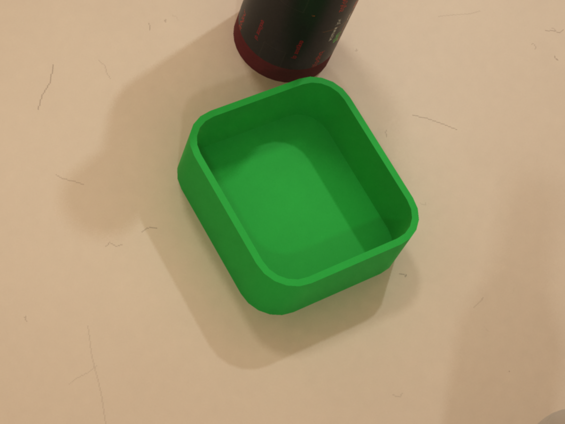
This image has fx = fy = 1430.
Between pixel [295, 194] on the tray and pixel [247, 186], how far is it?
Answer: 0.03 m.
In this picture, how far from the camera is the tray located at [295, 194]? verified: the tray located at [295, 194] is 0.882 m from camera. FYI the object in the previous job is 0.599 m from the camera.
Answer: 0.882 m.
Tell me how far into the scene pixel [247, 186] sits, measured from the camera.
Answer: 0.876 m.
